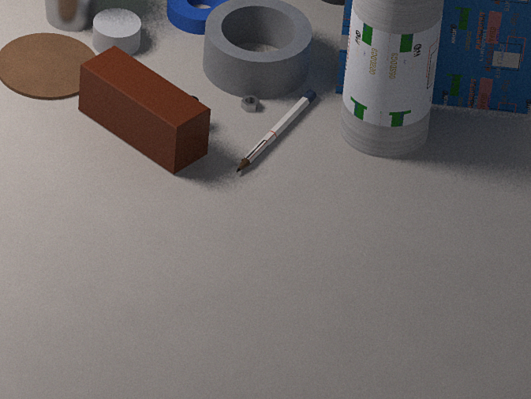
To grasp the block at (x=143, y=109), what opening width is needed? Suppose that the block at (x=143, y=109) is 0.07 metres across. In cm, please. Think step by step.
Physical span ≈ 7.0 cm (as stated)
So the width is 7.0 cm.
